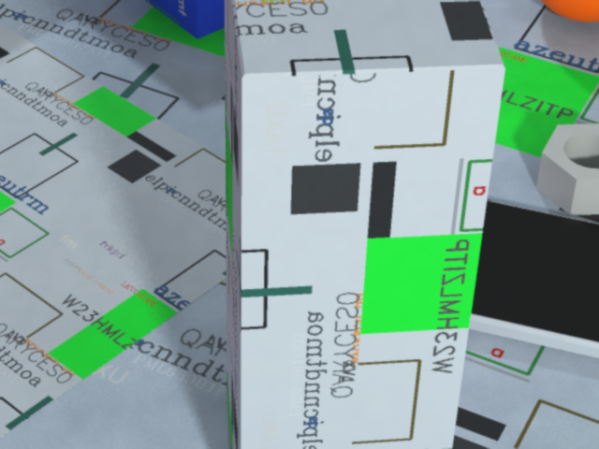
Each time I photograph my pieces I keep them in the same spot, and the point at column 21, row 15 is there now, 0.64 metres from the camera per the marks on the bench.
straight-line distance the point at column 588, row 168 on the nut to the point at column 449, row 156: 0.202 metres
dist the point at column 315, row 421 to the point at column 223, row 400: 0.075 metres
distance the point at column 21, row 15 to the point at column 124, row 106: 0.077 metres
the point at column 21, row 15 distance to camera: 0.64 metres
